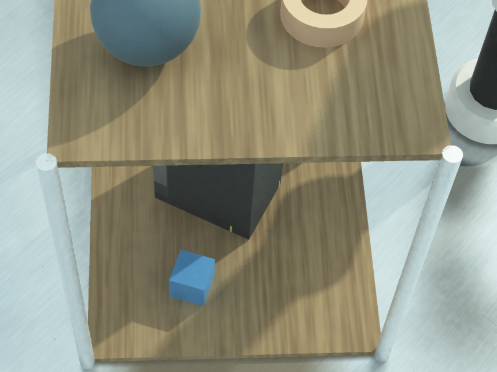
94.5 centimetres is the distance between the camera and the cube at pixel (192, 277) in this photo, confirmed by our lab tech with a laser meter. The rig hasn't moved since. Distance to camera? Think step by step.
Distance: about 94.5 cm (your figure)
So the depth is 94.5 cm.
